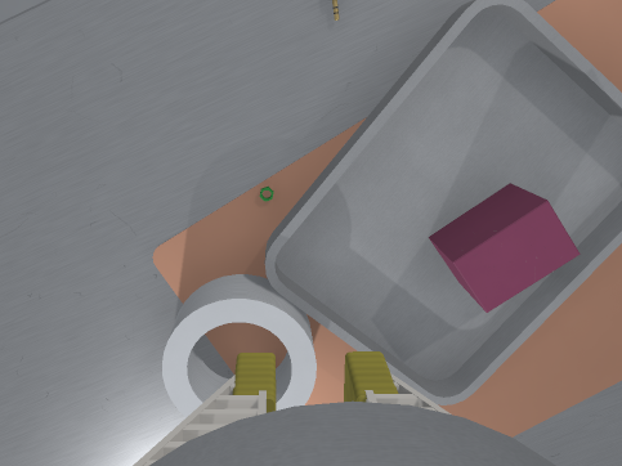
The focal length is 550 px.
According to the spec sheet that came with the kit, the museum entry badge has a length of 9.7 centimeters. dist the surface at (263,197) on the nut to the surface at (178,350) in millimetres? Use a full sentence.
From the surface at (263,197) on the nut to the surface at (178,350) it is 127 millimeters.
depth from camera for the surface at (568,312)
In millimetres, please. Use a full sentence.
In camera coordinates, the surface at (568,312) has a depth of 459 millimeters.
